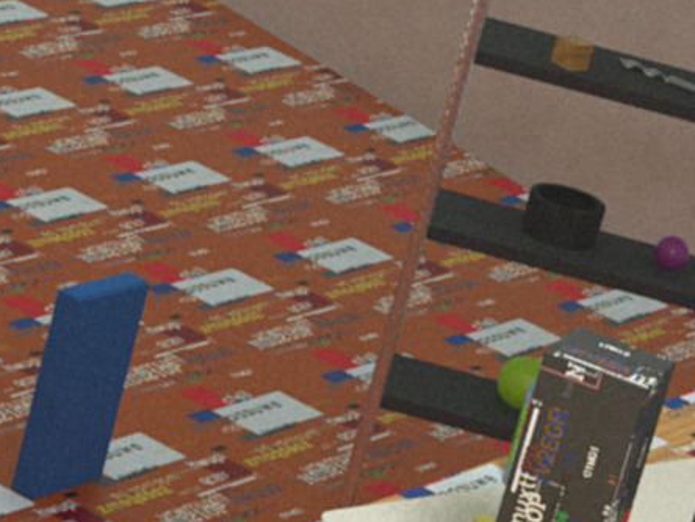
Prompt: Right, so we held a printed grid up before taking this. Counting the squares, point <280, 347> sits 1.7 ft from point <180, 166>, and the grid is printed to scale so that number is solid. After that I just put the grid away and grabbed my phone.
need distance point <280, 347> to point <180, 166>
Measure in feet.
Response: 1.7 ft

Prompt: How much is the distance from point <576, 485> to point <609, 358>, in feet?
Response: 0.2 ft

